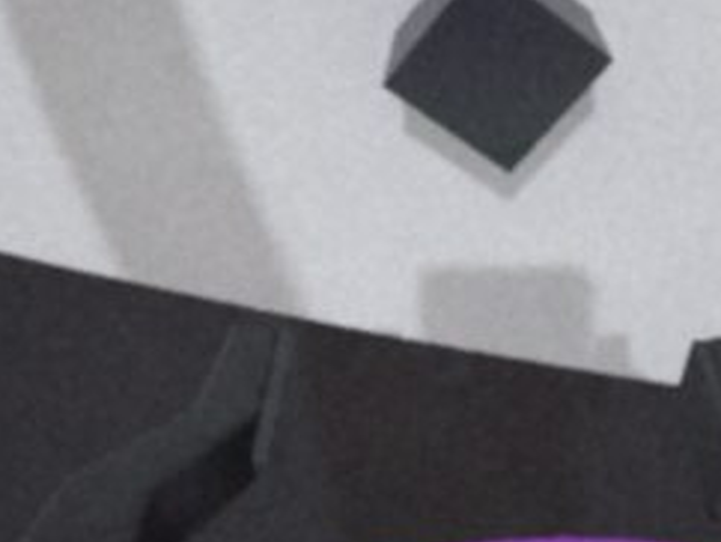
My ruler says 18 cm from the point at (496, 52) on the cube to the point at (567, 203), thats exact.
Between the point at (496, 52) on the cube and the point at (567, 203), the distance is 18 cm.
